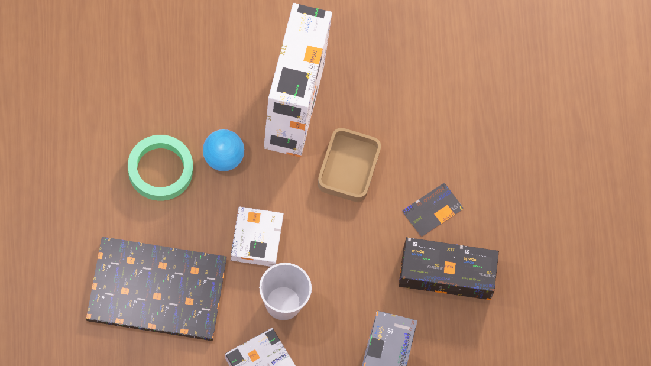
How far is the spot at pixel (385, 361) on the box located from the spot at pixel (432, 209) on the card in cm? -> 36 centimetres
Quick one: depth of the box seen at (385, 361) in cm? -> 315 centimetres
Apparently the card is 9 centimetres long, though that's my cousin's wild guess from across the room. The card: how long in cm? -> 8 centimetres
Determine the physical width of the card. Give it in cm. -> 5 centimetres
